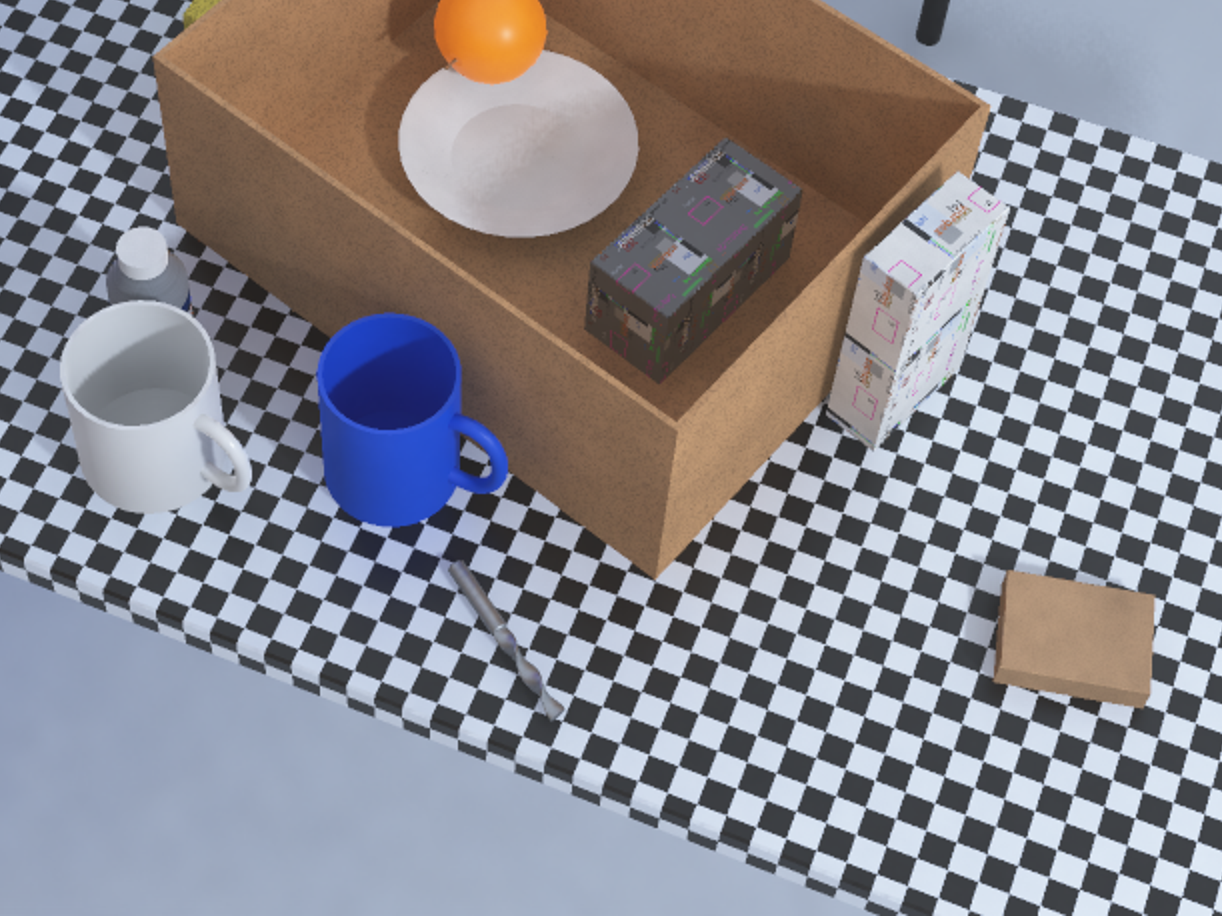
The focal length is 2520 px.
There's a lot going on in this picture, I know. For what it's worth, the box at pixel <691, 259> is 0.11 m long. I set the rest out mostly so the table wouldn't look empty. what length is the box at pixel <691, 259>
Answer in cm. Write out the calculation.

Real span ≈ 11.0 cm (your figure)
So the length is 11.0 cm.
